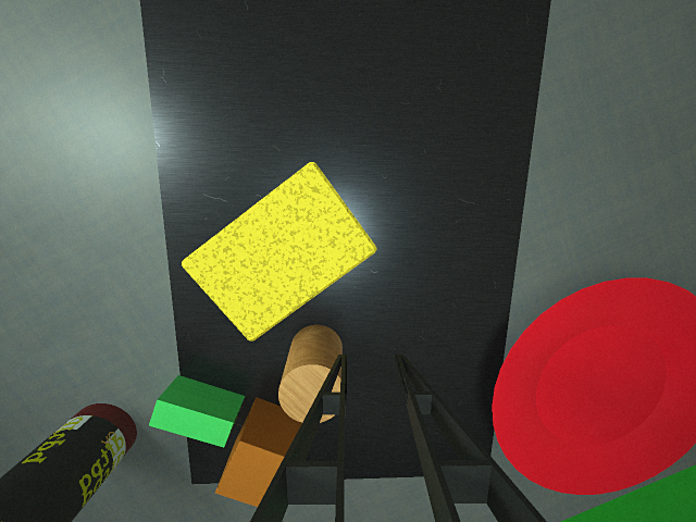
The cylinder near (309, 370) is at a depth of 197 millimeters.
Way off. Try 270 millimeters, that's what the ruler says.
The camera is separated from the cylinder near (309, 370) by 270 millimeters.
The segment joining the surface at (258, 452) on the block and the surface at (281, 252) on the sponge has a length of 203 millimeters.
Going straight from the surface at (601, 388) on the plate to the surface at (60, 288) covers 647 millimeters.
